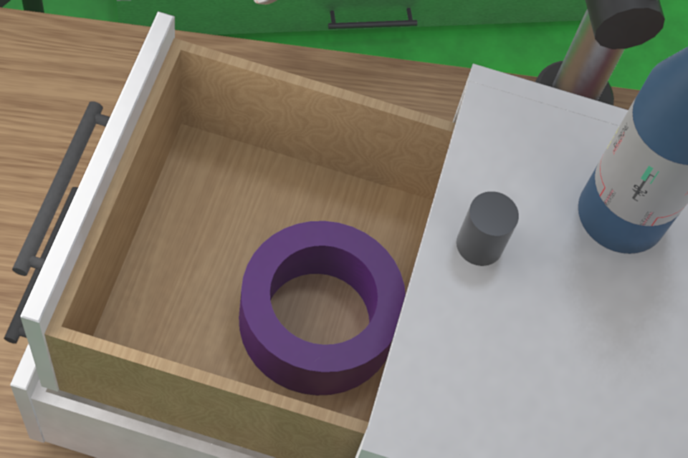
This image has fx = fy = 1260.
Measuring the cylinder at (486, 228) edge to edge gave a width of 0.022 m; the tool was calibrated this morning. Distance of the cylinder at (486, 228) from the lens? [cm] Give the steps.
Real size ~ 2.2 cm (as stated)
Edge pixels: (465, 217), (508, 239)
Size in pixels = sqrt((508 - 465)**2 + (239 - 217)**2) = 48 px
Distance from the camera = focal length * real size / size in pixels = 1260 * 2.2 / 48 = 57.8 cm
